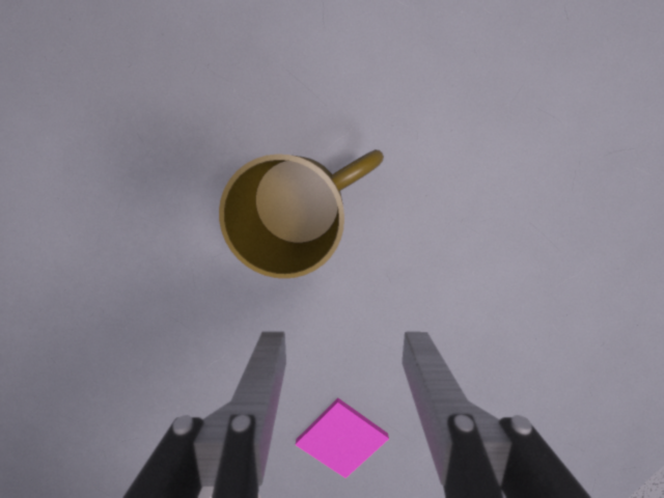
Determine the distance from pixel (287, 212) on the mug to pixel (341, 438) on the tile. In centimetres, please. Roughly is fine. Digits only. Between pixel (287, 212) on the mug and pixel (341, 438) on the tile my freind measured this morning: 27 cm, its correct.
27
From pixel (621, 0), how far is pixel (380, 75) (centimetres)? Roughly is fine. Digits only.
20
